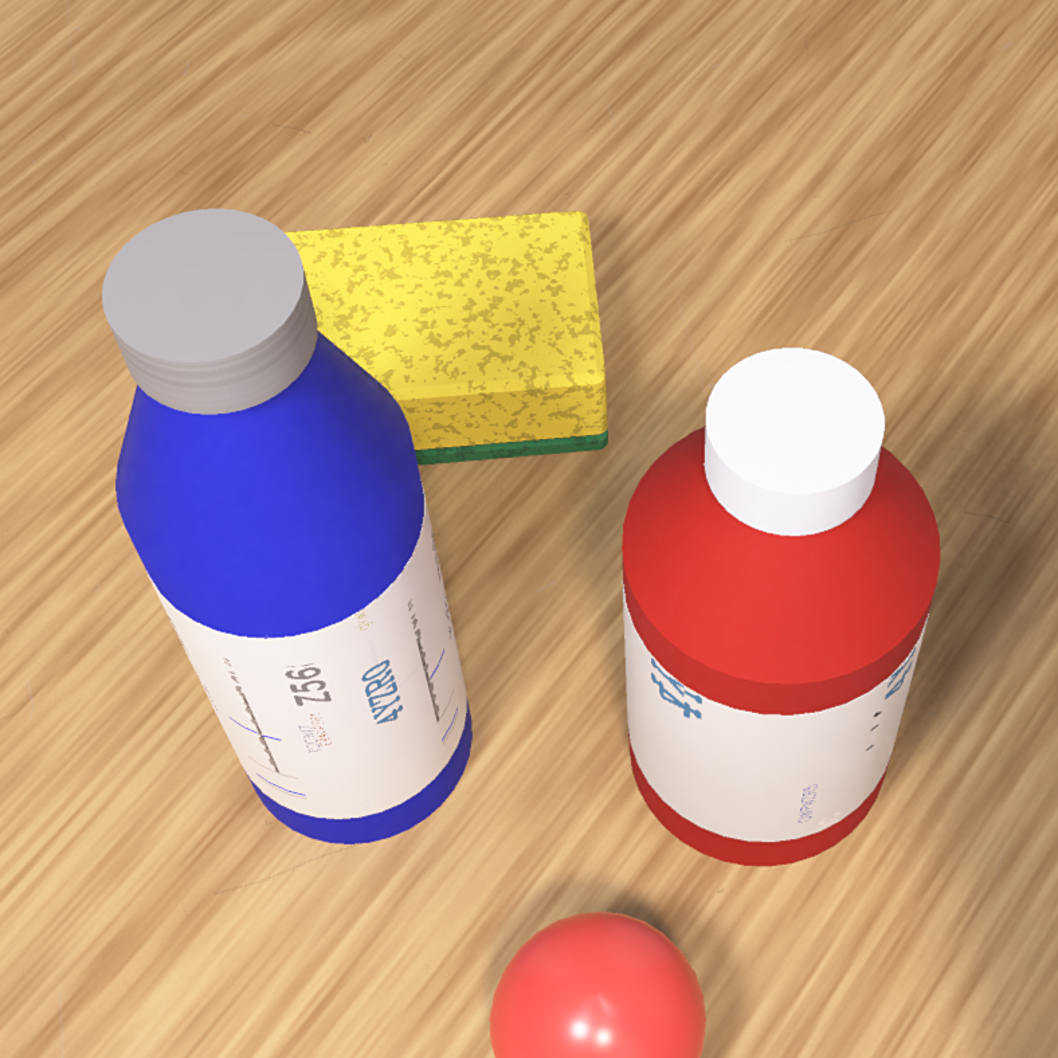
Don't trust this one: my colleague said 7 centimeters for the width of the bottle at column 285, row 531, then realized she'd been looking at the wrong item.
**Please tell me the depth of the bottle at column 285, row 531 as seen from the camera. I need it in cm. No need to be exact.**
approximately 29 centimeters

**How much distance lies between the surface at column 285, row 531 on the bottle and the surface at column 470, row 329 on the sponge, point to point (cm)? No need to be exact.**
approximately 15 centimeters

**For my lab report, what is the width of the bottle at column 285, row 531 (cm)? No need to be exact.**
approximately 5 centimeters

